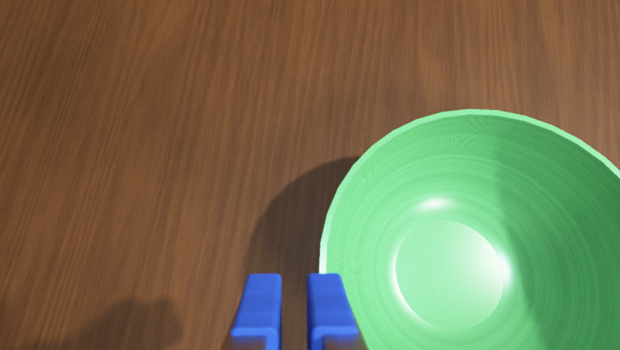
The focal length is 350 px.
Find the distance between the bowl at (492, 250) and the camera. About 22 centimeters
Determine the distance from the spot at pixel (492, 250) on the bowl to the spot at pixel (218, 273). About 17.4 centimeters
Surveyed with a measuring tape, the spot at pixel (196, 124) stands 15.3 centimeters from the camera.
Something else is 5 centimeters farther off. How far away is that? 20.3 centimeters
